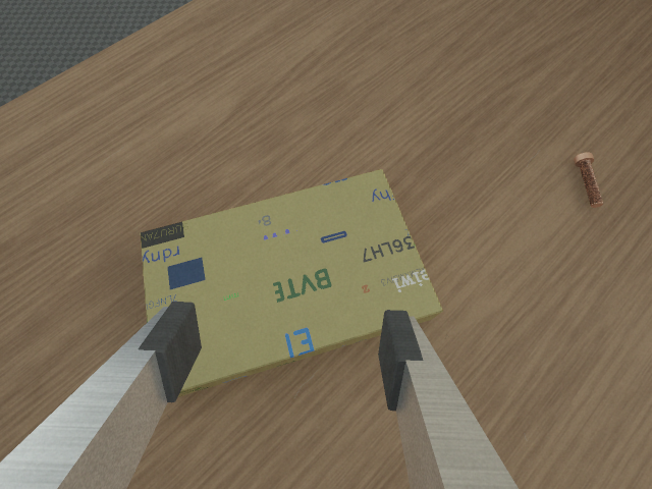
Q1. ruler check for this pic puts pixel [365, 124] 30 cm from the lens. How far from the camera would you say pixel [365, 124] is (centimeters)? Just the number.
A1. 30

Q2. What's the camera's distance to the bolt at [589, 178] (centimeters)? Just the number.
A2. 26.1

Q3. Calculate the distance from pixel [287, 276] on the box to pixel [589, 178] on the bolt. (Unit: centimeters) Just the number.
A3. 24.8

